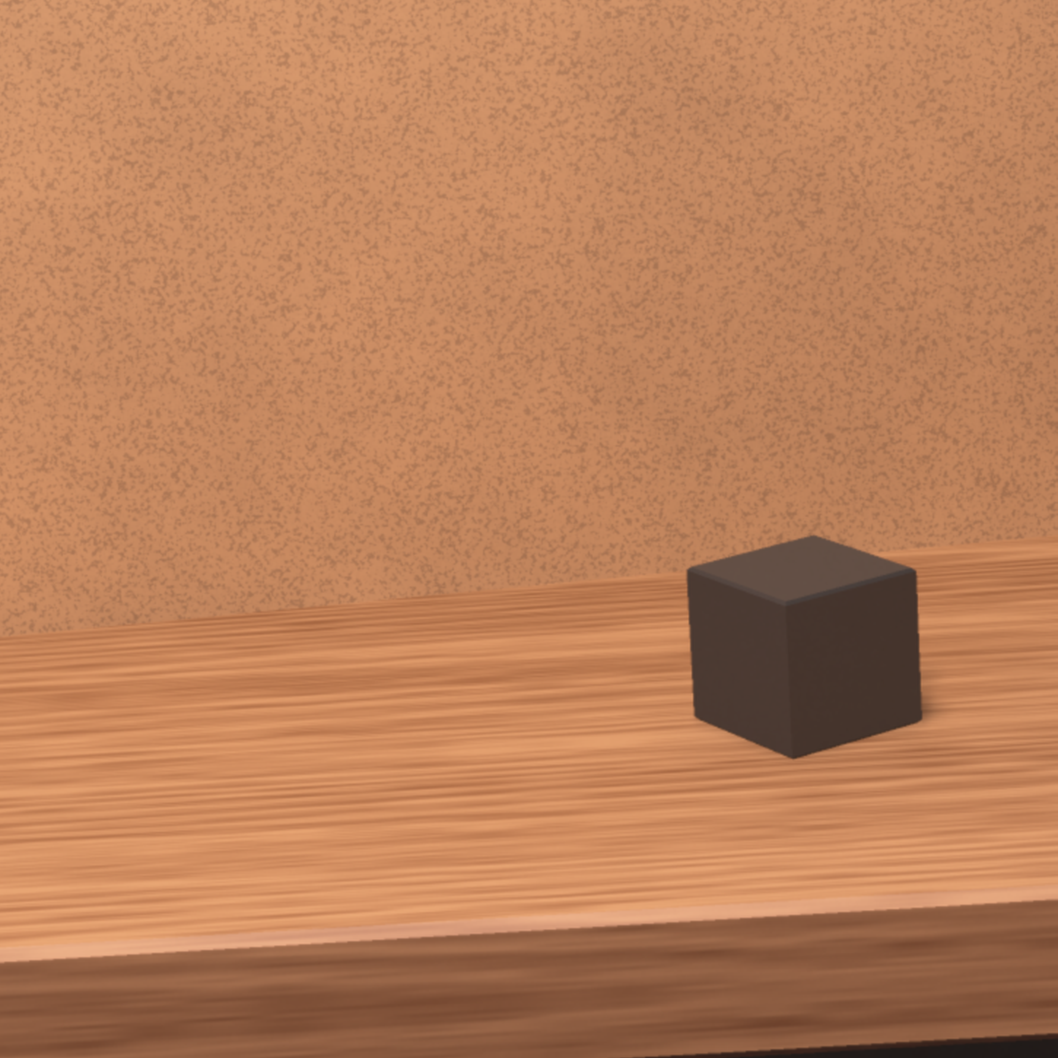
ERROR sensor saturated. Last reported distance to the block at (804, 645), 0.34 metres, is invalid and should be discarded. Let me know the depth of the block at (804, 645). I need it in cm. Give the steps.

Actual size ≈ 4.7 cm
Opposite edges: (690, 653), (918, 641)
Size in pixels = √((918 - 690)² + (653 - 641)²) = 228 px
Focal length ≈ 3740 px
Depth = focal length × actual size / size in pixels = 3740 × 4.7 / 228 = 77.1 cm
